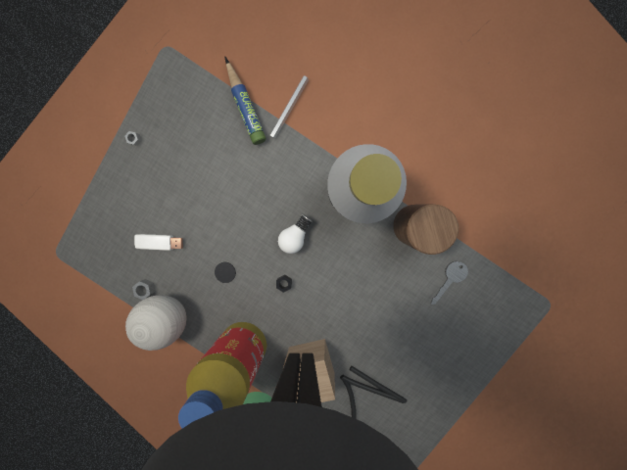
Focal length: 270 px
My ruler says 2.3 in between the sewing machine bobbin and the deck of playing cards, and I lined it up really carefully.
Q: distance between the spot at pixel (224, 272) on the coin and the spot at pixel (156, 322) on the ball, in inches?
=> 3.2
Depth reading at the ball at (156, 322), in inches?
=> 10.5
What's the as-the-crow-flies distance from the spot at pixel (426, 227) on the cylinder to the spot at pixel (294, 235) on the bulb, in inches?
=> 4.9
